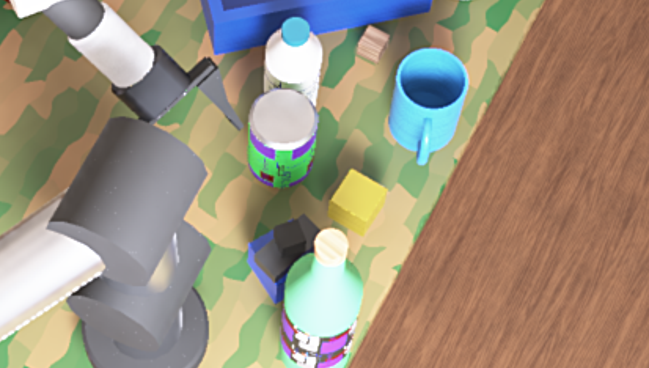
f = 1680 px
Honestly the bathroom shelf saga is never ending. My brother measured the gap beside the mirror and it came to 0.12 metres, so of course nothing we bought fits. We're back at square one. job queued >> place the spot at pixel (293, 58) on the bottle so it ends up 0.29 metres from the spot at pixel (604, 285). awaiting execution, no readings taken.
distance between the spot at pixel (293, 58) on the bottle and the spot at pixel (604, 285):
1.13 metres.
